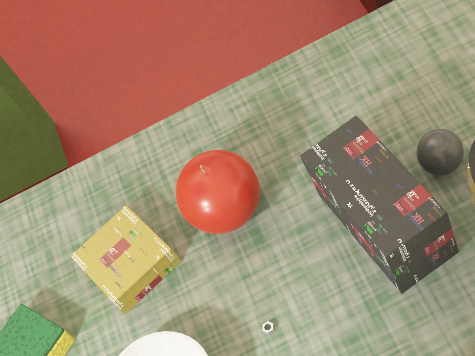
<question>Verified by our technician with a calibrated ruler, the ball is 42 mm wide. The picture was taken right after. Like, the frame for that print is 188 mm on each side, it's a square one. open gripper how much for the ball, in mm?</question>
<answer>42 mm</answer>
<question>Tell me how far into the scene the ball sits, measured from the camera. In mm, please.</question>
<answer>926 mm</answer>
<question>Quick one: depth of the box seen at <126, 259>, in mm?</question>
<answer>982 mm</answer>
